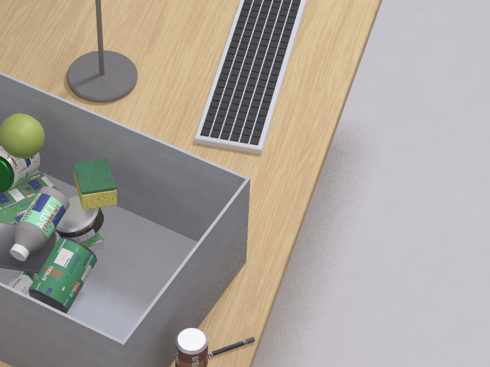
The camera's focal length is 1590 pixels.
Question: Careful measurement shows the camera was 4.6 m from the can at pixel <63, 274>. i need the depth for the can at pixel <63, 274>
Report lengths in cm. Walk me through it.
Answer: Depth ≈ 460.0 cm (from the question)
There's nothing to calculate: the depth is 460.0 cm.
